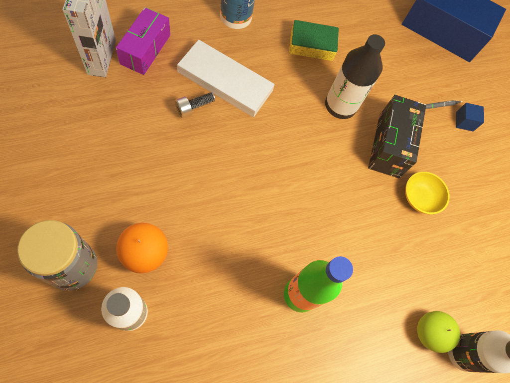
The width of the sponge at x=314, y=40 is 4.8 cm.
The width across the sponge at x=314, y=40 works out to 4.8 cm.
